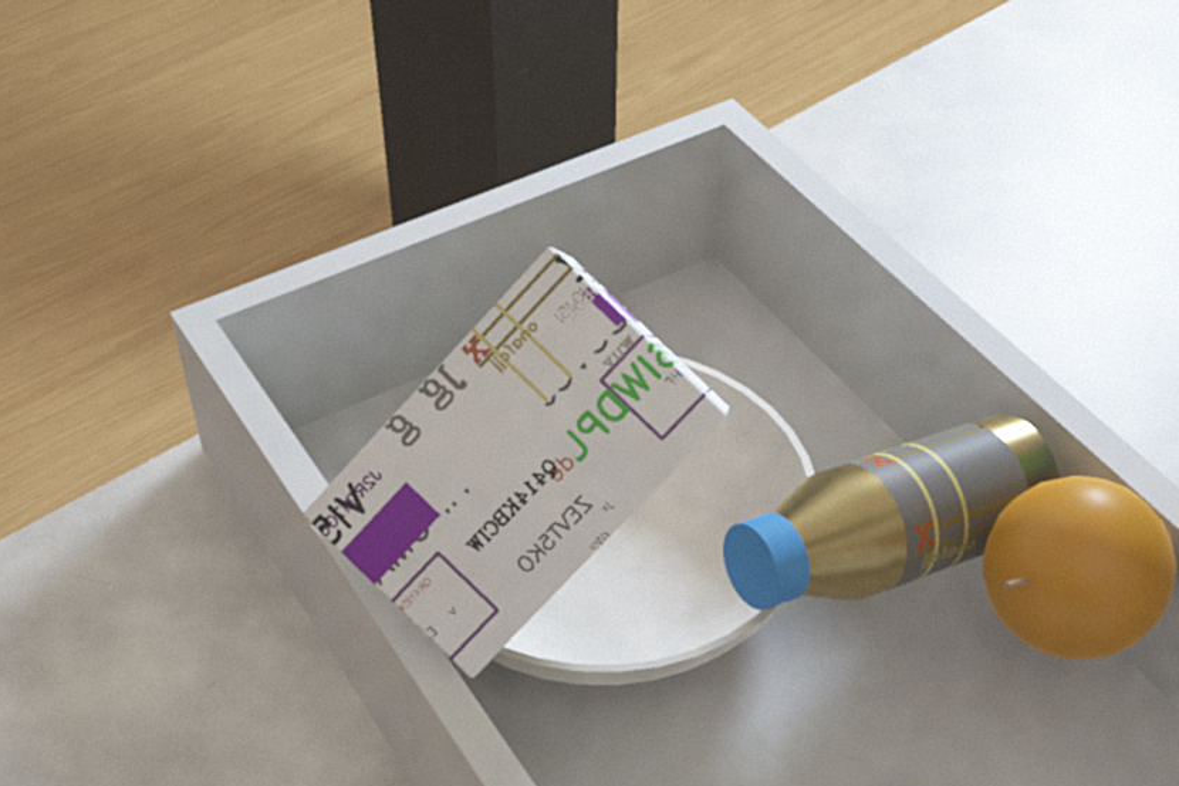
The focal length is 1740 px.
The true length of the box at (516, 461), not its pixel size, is 116 mm.
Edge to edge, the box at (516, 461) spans 74 mm.
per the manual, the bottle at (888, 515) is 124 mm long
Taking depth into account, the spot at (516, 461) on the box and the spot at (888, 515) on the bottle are 130 mm apart.
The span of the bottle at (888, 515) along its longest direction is 124 mm.
